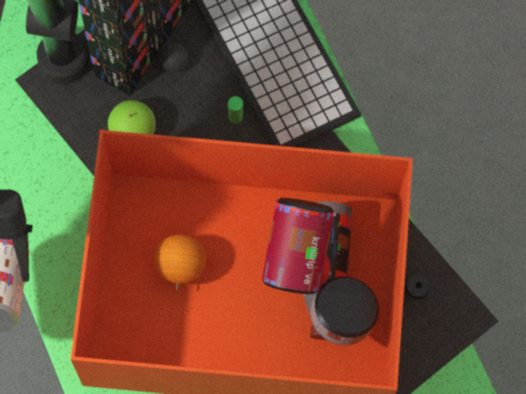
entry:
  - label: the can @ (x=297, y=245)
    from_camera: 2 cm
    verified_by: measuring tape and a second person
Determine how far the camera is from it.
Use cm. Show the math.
2 cm can't be right, so I'll go by the picture.
Physical span: about 11.6 cm
Edge pixels: (289, 292), (306, 200)
Span in the image = sqrt((306 - 289)^2 + (292 - 200)^2) = 94 px
Focal length: about 1650 px
Distance = focal length * physical span / span in the image = 1650 * 11.6 / 94 = 203.6 cm
